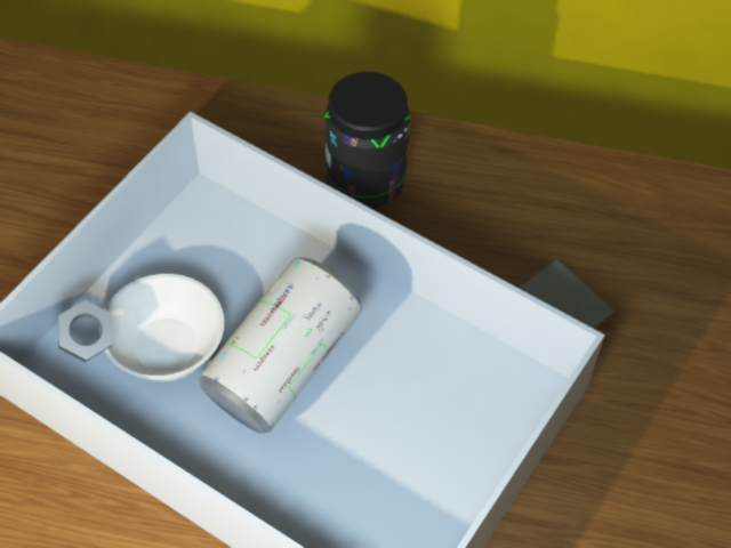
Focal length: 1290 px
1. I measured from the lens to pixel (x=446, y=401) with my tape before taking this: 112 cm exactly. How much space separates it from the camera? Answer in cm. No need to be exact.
112 cm.
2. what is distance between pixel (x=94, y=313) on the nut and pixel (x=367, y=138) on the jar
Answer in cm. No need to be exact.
Approx. 29 cm.
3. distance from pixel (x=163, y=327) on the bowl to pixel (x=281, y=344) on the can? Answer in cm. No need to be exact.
Approx. 15 cm.
